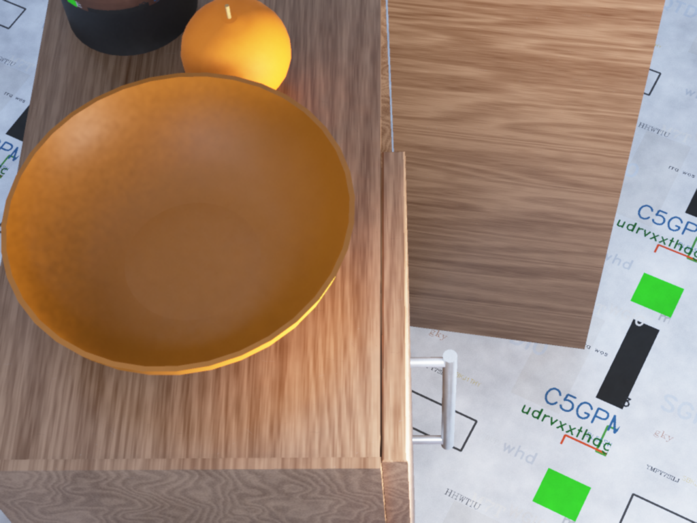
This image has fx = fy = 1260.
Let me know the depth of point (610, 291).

Roughly 141.8 cm.

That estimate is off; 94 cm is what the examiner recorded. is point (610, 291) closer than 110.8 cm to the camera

yes

